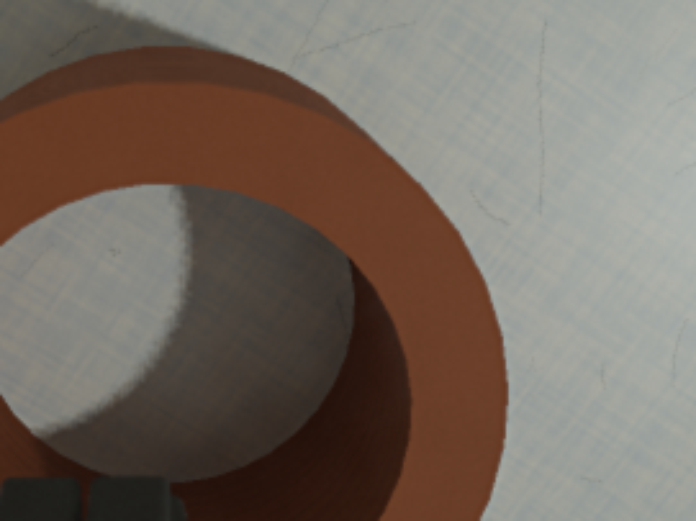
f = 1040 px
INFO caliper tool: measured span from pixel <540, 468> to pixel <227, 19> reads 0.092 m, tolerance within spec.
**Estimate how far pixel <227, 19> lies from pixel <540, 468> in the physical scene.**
0.092 m

